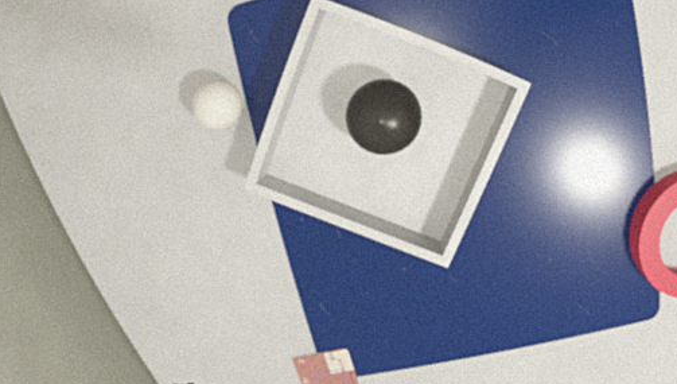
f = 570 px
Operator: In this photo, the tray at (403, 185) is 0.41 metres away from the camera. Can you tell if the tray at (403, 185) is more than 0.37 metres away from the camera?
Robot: Yes
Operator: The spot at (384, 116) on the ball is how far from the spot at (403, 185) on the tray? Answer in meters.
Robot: Straight line: 0.08 metres.
